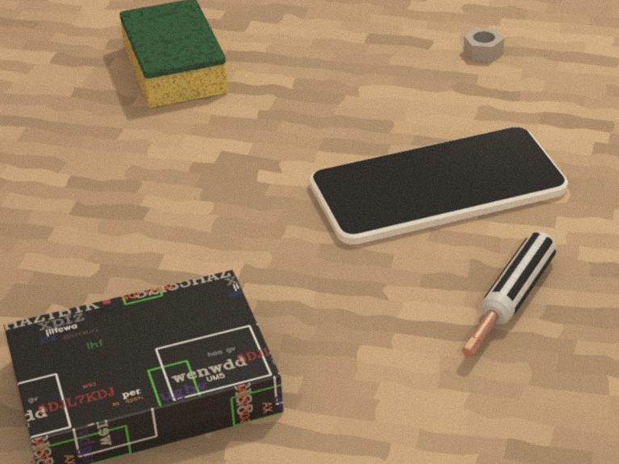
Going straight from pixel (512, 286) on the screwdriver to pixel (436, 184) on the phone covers 0.12 meters.
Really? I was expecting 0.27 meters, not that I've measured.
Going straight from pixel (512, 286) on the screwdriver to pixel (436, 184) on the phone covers 0.12 meters.
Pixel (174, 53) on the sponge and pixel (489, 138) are 0.23 meters apart.
